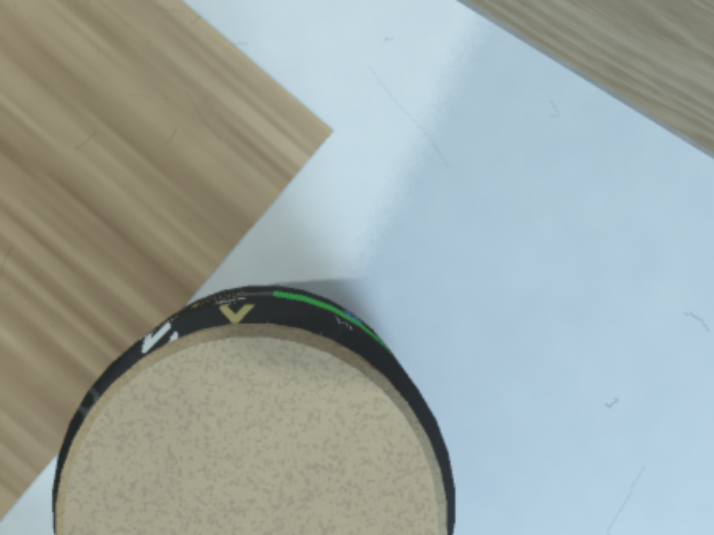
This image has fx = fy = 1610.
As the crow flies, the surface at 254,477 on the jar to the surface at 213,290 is 13.7 cm.
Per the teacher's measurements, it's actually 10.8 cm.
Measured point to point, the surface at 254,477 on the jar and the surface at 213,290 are 10.8 cm apart.
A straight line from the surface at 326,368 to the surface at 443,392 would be 10.9 cm long.
